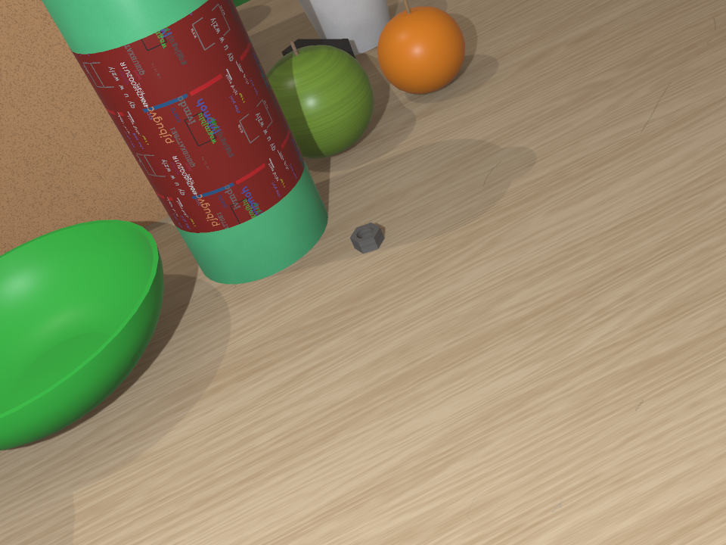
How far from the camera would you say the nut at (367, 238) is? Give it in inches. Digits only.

18.5

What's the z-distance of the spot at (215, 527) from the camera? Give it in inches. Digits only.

14

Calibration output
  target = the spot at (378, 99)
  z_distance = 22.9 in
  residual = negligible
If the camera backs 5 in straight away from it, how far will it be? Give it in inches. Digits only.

27.9

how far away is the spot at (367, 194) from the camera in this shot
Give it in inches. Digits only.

19.2

